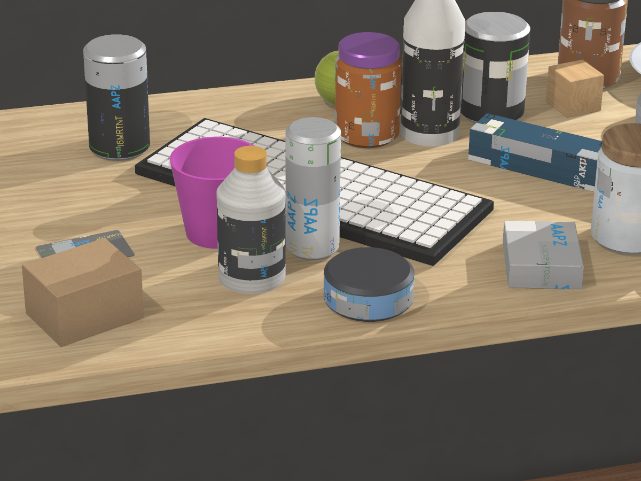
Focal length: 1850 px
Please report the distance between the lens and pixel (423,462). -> Roughly 2.73 meters.
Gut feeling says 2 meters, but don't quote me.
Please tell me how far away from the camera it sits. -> Roughly 2.73 meters.
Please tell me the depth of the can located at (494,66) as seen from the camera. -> Roughly 2.02 meters.
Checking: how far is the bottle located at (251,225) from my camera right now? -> Roughly 1.72 meters.
